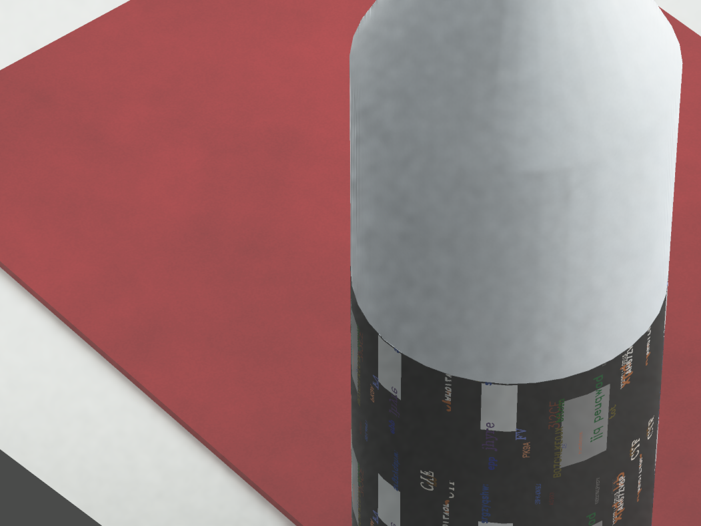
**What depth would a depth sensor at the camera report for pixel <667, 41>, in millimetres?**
Its depth is about 1100 millimeters.

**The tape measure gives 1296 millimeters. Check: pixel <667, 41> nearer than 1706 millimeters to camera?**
yes

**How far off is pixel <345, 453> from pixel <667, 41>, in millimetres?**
It comes to 315 millimeters.

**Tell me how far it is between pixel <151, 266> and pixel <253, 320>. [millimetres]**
Straight line: 50 millimeters.

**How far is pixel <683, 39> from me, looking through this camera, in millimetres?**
It's 1729 millimeters away.

